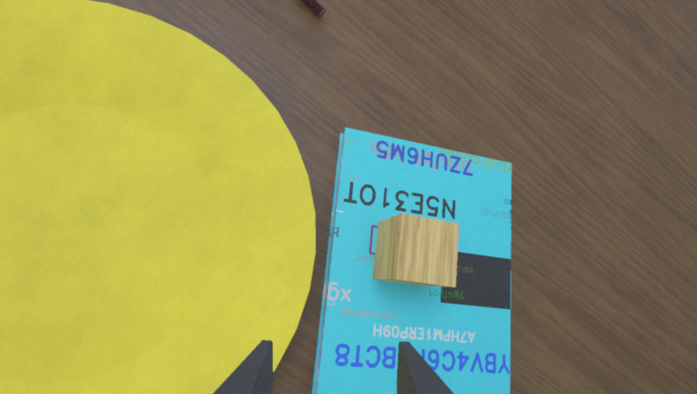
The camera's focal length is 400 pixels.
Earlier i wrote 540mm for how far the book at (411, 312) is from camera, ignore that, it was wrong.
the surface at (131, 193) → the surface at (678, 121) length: 476mm
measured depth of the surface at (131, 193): 230mm
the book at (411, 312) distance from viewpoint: 258mm
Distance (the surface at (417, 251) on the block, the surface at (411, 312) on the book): 53mm
